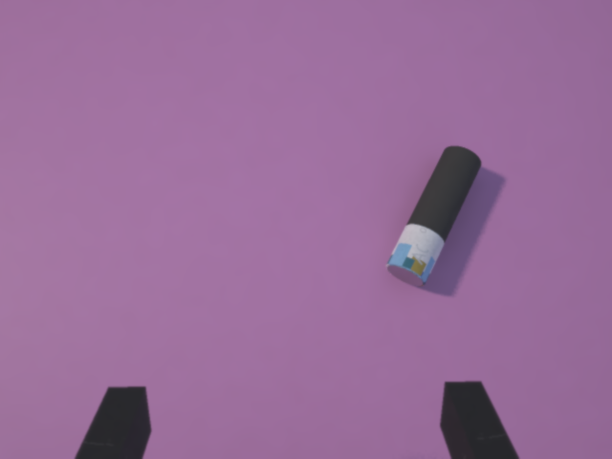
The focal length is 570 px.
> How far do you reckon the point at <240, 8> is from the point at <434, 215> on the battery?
Around 0.119m.
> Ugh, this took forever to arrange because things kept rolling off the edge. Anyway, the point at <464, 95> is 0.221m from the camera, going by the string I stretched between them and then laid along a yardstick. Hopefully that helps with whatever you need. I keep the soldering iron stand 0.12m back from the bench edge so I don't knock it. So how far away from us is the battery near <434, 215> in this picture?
Around 0.189m.
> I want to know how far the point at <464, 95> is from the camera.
0.221m.
